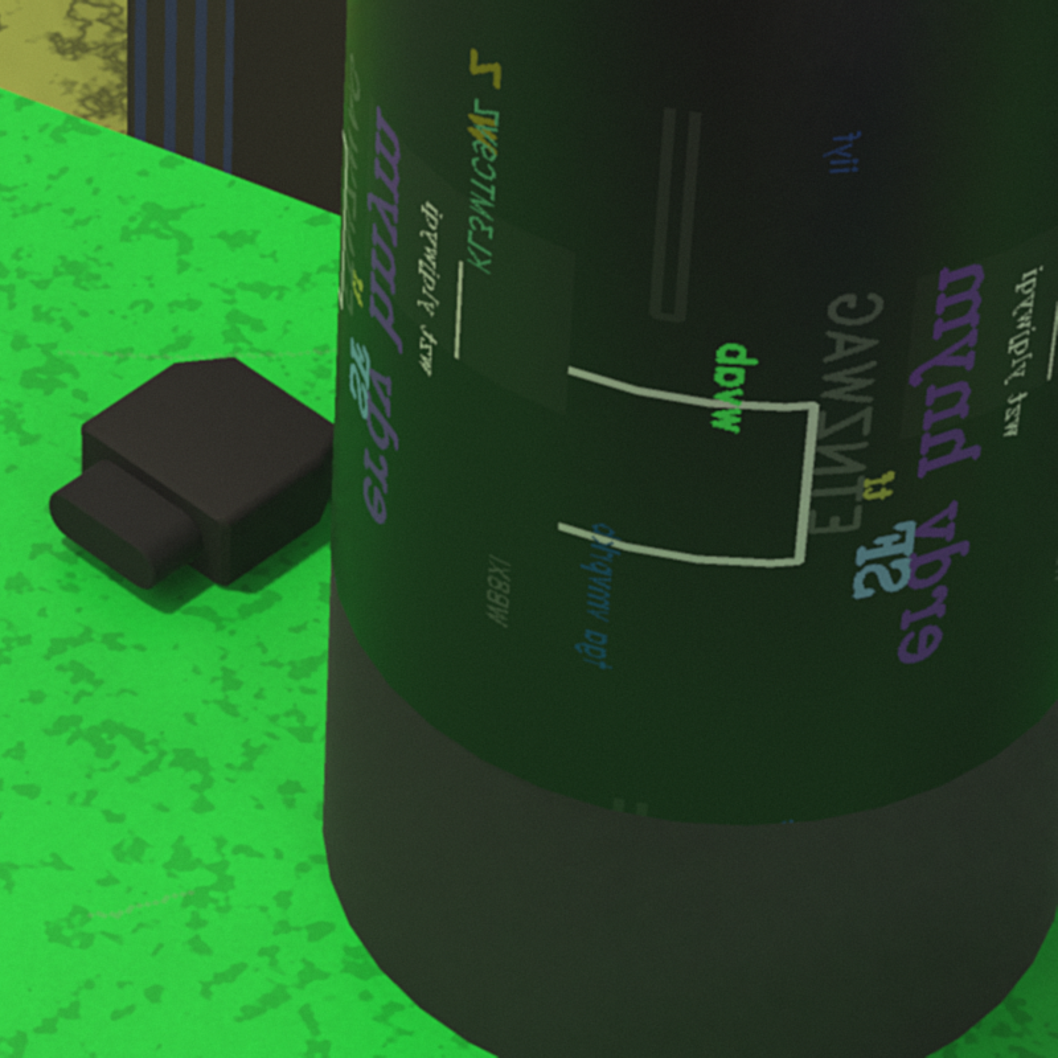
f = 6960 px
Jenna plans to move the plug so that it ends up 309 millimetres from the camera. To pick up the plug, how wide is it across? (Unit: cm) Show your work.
Depth ≈ 74.1 cm
Edge pixels: (99, 412), (288, 541)
Apparent span = √((288 - 99)² + (541 - 412)²) = 229 px
Real span = depth · apparent span / focal length = 74.1 · 229 / 6960 = 2.4 cm
